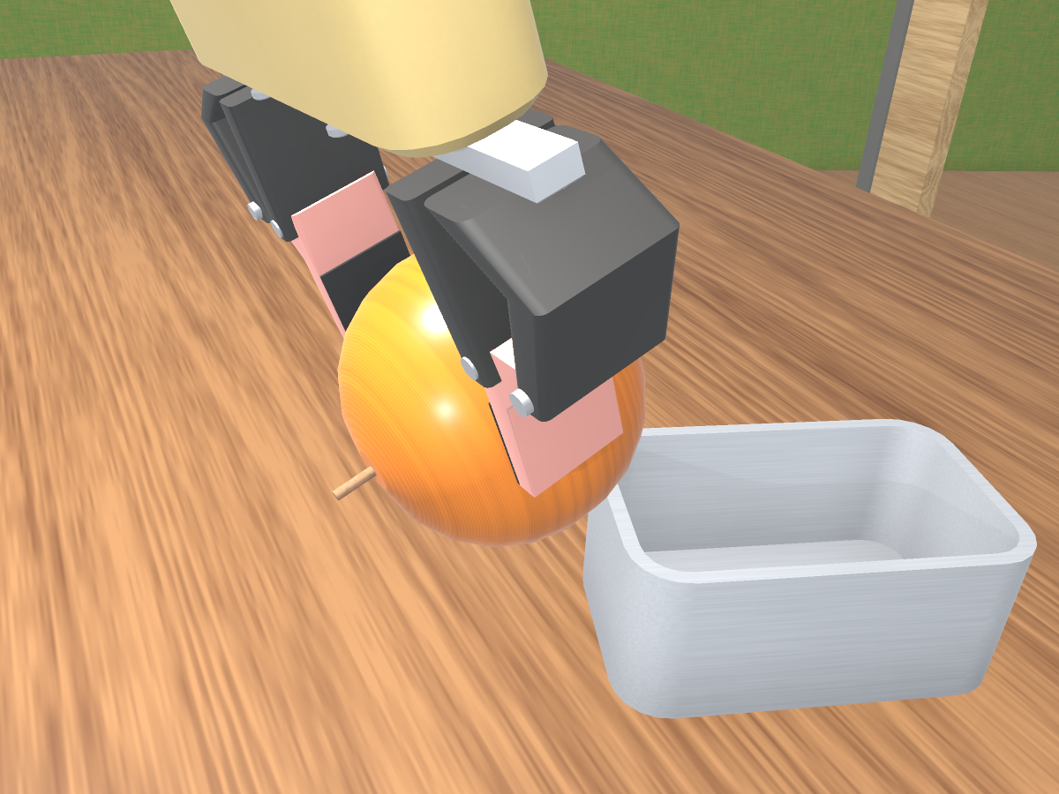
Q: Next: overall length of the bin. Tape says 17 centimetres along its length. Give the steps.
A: Physical span = 17.0 cm (your figure)
No estimate is needed, so the answer is 17.0 cm.
